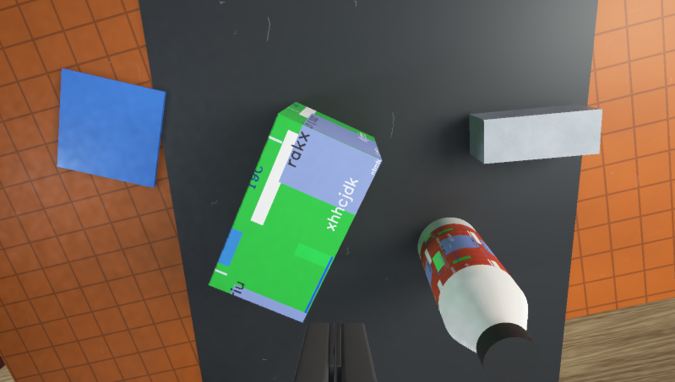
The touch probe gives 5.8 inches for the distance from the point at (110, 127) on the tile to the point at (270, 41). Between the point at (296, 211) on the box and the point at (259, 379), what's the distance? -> 9 inches
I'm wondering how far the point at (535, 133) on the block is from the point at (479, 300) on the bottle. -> It comes to 5.1 inches.
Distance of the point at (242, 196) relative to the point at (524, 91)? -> 9.5 inches
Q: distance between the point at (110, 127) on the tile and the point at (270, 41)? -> 5.8 inches
